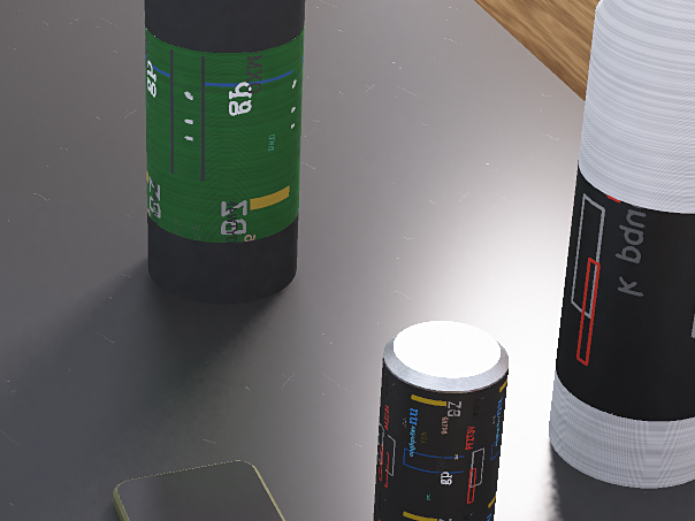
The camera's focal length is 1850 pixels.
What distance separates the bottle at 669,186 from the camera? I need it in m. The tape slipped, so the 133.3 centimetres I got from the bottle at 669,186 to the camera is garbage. 0.841 m.
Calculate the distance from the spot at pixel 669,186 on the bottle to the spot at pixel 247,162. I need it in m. 0.271 m.
